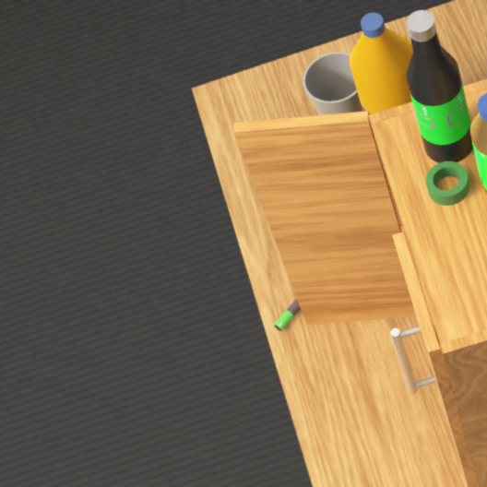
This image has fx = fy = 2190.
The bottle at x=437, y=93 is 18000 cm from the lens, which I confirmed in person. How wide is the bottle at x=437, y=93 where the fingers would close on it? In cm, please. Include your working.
18000 cm can't be right, so I'll go by the picture.
Depth ≈ 244.8 cm
Edges: (410, 92), (461, 81)
Size in pixels = √((461 − 410)² + (92 − 81)²) = 52 px
Actual size = depth × size in pixels / focal length = 244.8 × 52 / 2190 = 5.8 cm
